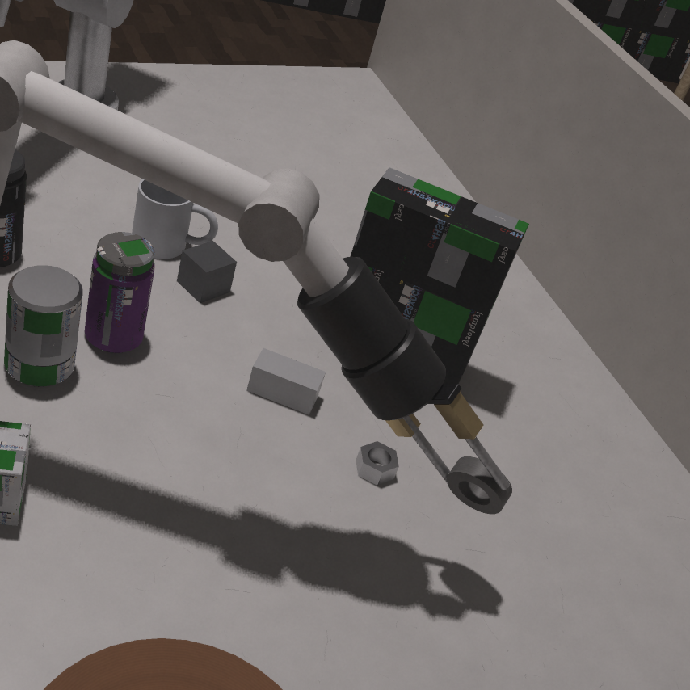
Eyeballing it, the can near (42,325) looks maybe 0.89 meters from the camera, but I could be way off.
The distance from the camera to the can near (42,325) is 1.06 meters.
